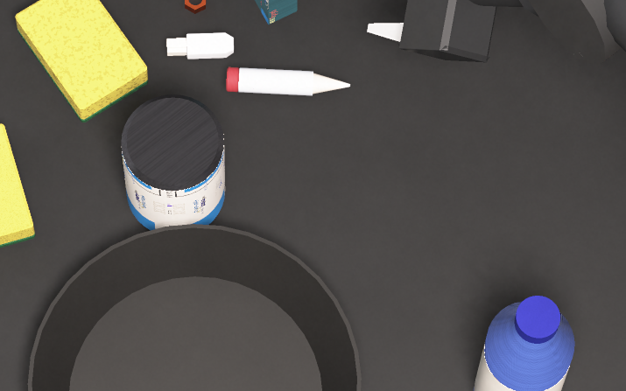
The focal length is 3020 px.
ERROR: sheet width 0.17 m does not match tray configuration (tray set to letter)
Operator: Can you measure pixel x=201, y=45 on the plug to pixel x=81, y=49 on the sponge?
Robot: 0.09 m
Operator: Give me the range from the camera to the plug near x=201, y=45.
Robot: 2.29 m
